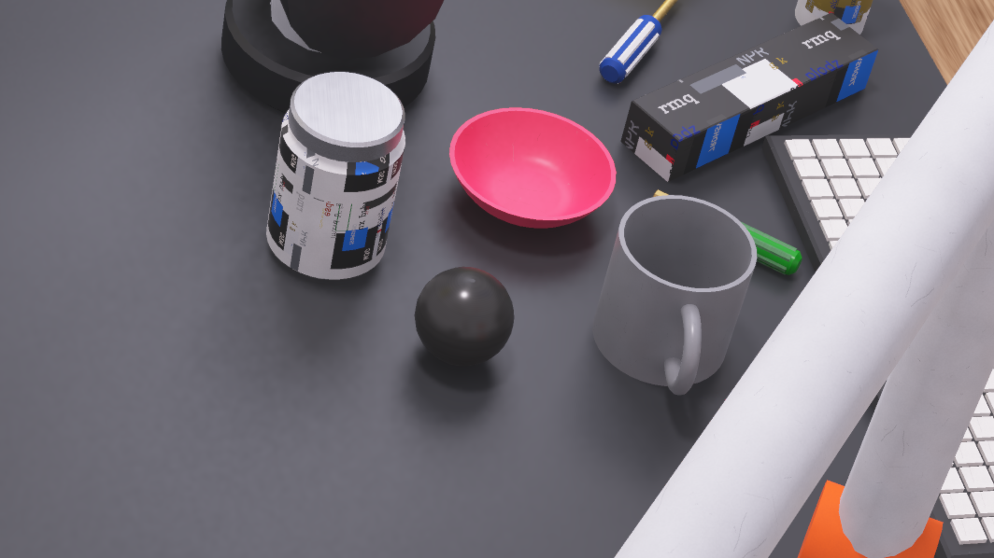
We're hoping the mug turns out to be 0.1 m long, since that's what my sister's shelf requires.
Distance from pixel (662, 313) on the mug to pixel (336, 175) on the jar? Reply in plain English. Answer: From pixel (336, 175) on the jar to pixel (662, 313) on the mug it is 0.2 m.
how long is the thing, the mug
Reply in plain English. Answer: The overall length of the mug works out to 0.11 m.
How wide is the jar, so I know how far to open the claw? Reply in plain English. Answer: The physical width of the jar comes out to 0.07 m.
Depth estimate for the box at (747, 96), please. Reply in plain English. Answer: Along the camera's viewing axis, the box at (747, 96) is 1.65 m out.
